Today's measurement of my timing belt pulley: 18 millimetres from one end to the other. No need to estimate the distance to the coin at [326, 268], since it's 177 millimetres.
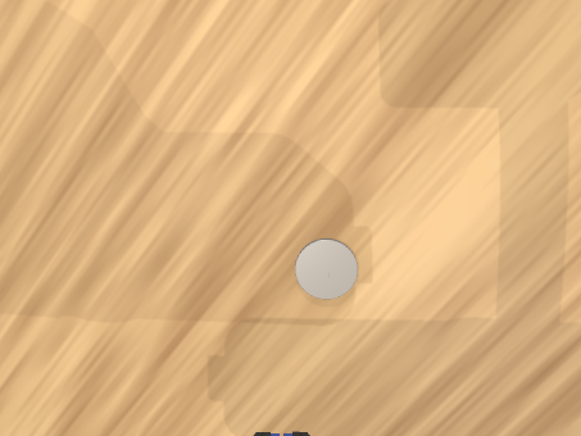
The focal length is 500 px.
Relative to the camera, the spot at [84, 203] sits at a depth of 178 millimetres.
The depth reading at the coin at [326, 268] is 177 millimetres.
